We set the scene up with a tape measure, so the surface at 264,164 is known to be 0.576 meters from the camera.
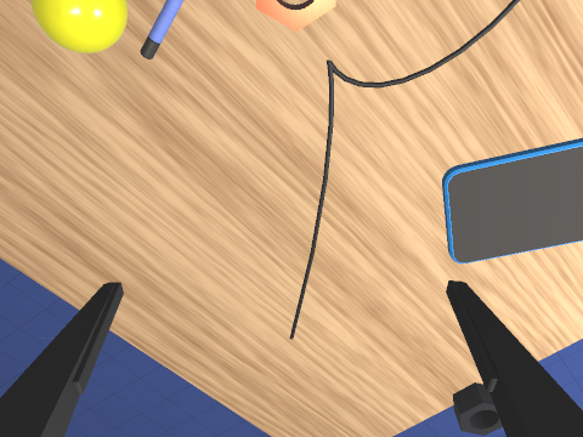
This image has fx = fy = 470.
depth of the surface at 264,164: 0.576 meters.
